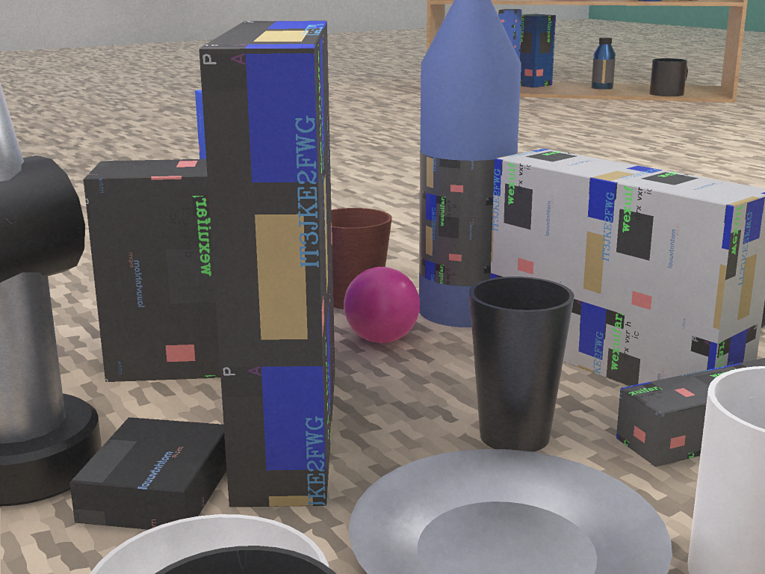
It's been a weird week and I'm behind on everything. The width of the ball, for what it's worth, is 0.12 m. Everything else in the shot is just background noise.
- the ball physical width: 0.12 m
